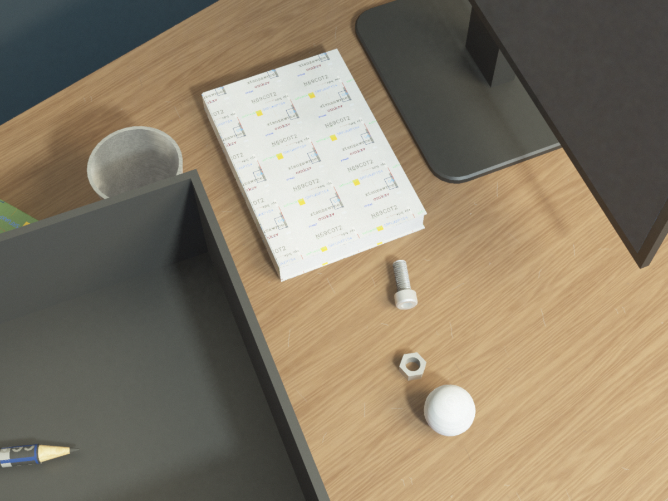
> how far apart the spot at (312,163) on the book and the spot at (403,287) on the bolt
14.1cm
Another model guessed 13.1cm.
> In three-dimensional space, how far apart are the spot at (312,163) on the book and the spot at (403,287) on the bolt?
14.1cm
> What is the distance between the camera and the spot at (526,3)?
Its depth is about 78.8cm.
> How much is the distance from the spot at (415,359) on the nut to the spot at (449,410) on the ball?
Just about 6.8cm.
